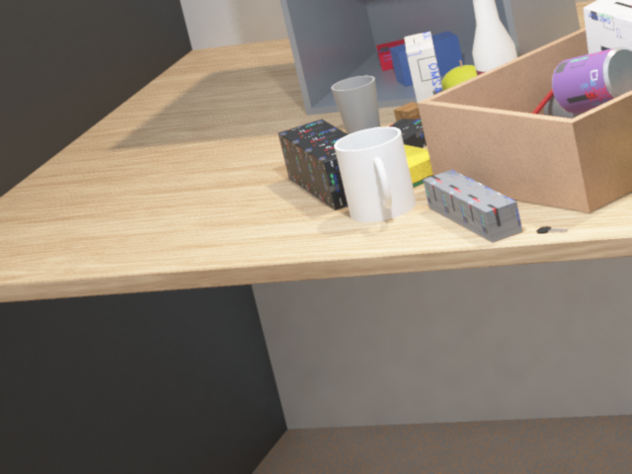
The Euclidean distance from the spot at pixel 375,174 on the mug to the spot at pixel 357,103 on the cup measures 0.31 meters.
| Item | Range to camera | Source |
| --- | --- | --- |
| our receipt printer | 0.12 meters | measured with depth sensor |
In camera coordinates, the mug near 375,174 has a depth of 2.9 meters.
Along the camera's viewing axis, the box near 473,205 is 2.77 meters out.
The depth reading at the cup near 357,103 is 3.19 meters.
